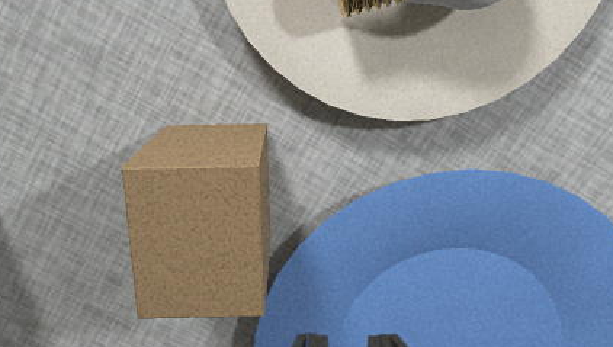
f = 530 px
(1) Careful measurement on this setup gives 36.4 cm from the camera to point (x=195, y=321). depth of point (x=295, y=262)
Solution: 33.3 cm
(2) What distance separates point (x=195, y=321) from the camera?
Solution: 36.4 cm
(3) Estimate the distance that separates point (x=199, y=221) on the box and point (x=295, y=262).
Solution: 10.4 cm
